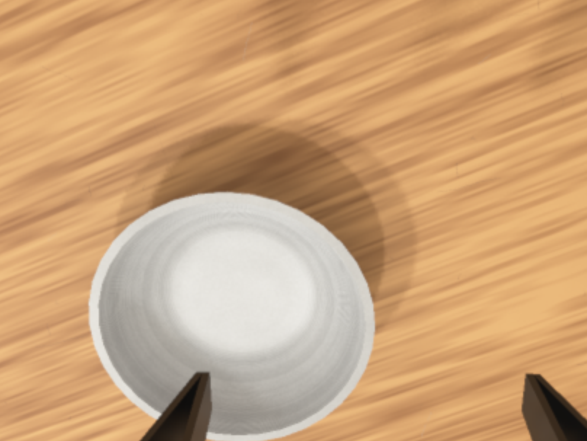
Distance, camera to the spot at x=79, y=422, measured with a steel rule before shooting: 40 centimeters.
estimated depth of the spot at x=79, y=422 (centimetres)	40
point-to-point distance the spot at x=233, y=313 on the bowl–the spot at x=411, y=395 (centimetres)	10.2
